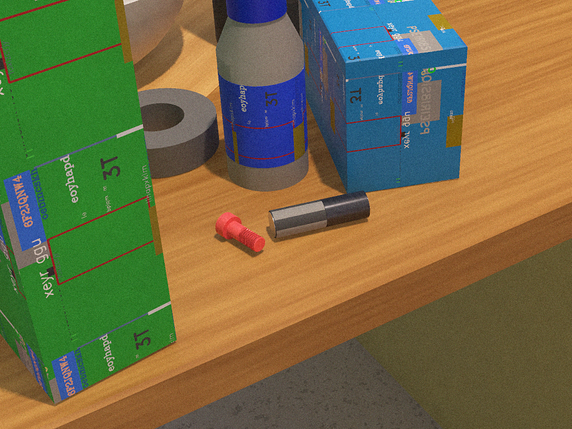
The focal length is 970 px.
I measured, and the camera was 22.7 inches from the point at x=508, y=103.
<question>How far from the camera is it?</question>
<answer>22.7 inches</answer>
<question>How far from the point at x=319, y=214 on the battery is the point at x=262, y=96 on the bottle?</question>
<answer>2.5 inches</answer>
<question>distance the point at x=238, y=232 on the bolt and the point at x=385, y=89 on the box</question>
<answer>3.9 inches</answer>
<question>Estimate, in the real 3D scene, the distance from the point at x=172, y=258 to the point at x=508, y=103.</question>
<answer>9.1 inches</answer>
